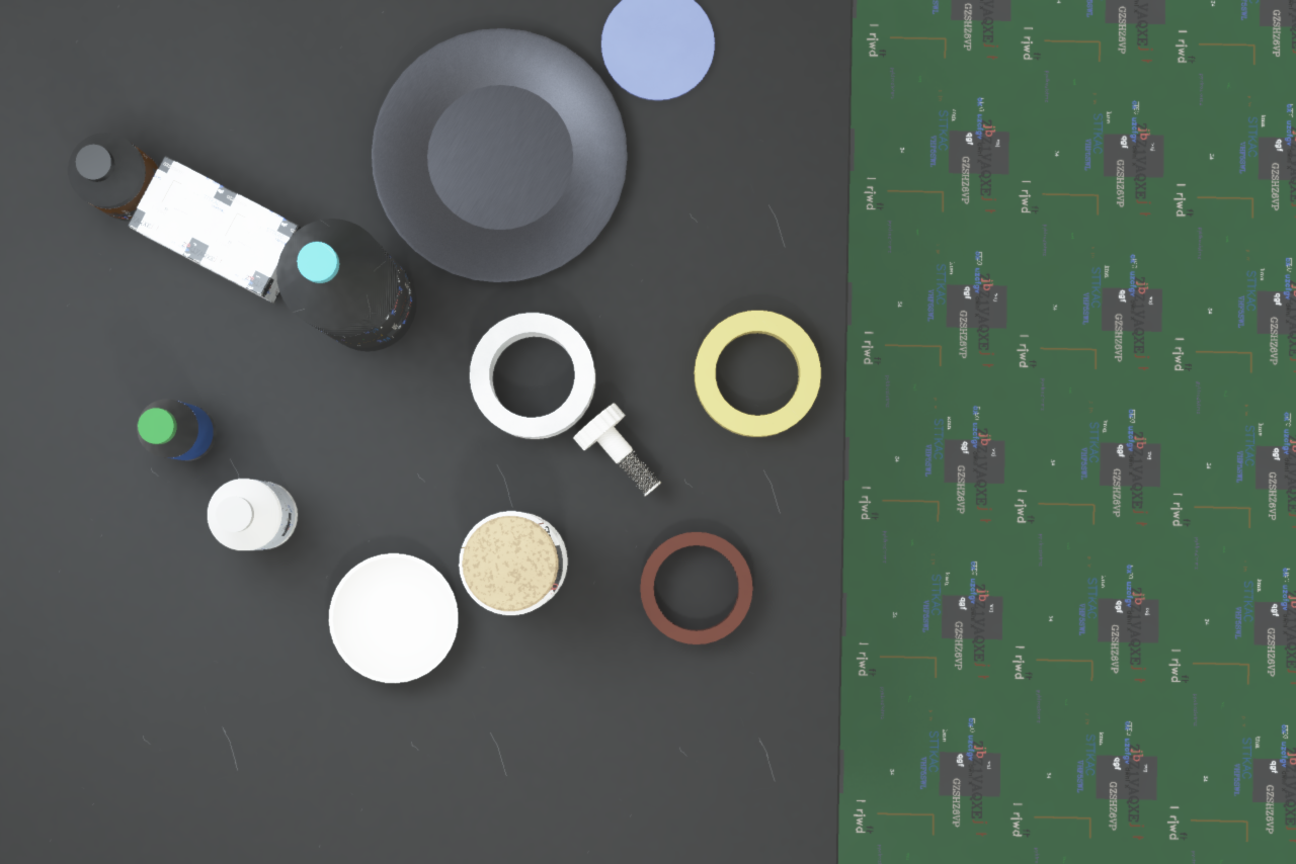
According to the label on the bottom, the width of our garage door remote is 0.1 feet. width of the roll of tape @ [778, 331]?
0.4 feet.
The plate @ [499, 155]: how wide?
0.8 feet.
